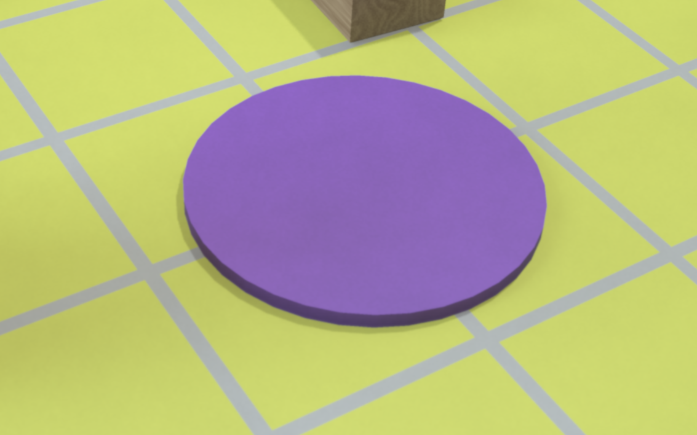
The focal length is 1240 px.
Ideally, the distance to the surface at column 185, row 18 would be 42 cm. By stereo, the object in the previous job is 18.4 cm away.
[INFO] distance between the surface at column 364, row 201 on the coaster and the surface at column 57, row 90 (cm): 8.9
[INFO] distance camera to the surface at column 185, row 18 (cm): 34.7
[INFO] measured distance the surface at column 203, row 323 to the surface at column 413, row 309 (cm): 4.4
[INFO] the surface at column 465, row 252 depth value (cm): 27.7
